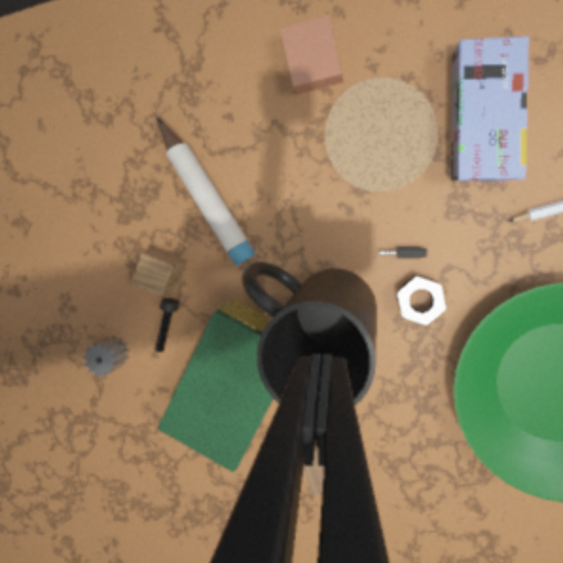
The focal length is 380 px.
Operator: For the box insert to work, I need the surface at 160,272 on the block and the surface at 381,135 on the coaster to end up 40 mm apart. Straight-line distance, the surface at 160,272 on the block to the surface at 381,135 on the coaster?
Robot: 206 mm
